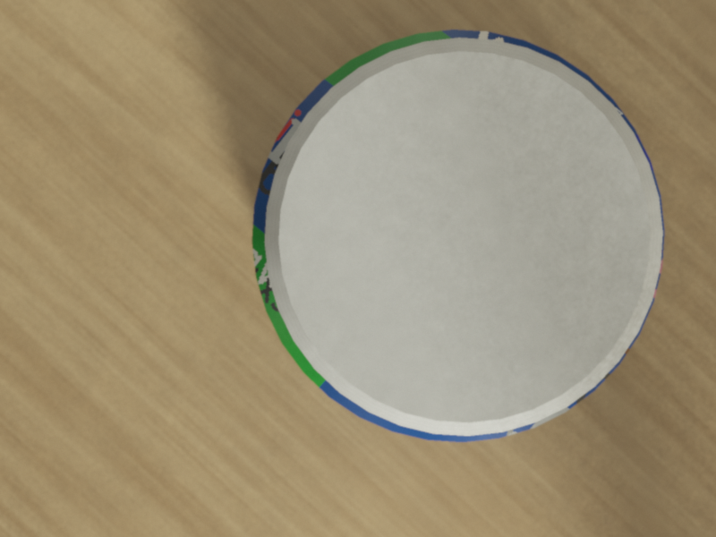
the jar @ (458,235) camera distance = 0.372 metres
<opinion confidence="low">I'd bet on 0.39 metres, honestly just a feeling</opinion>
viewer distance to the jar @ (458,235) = 0.372 metres
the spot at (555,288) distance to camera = 0.372 metres
